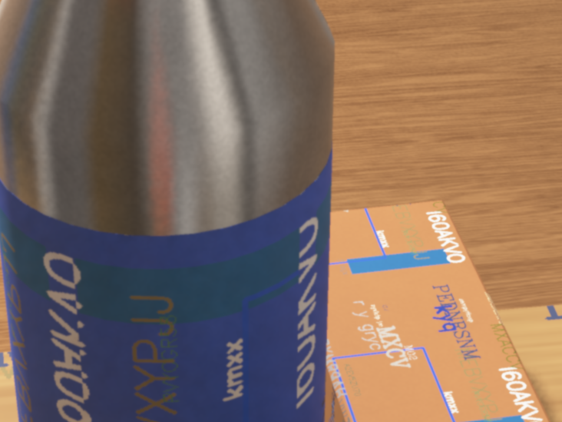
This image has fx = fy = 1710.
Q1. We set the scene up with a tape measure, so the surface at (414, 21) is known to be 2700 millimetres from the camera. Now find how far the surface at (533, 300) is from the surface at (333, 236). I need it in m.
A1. 1.614

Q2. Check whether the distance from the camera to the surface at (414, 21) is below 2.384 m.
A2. no

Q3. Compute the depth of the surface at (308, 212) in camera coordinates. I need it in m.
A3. 0.384

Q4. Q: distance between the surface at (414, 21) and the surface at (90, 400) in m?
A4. 2.344

